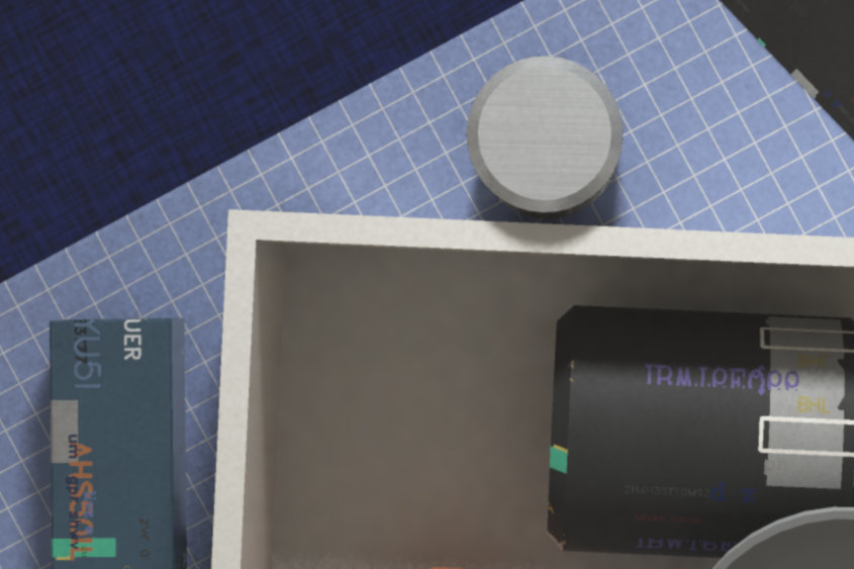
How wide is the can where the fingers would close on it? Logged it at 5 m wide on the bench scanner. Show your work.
5 m can't be right, so I'll go by the picture.
Distance from the camera: about 110.2 cm
Opposite edges: (489, 79), (601, 191)
Size in the image = sqrt((601 - 489)^2 + (191 - 79)^2) = 158 px
Focal length: about 3260 px
Real size = distance from the camera * size in the image / focal length = 110.2 * 158 / 3260 = 5.3 cm
